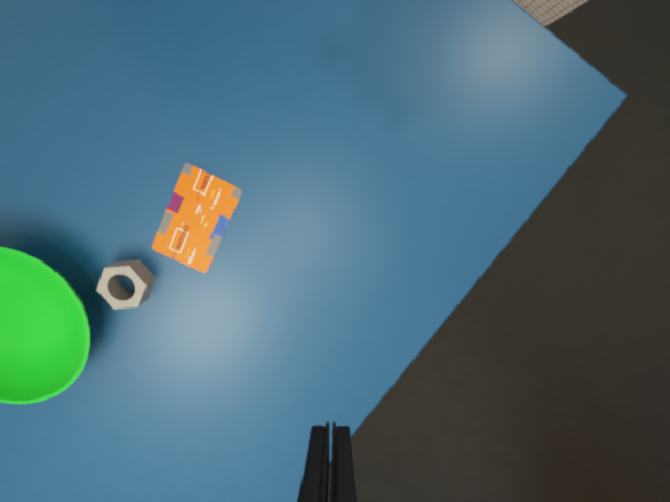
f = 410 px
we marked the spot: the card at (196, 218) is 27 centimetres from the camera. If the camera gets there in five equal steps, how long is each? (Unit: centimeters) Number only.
5.4
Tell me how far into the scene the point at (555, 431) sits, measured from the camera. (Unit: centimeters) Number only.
90.5
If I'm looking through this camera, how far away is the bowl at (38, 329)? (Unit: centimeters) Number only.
28.7
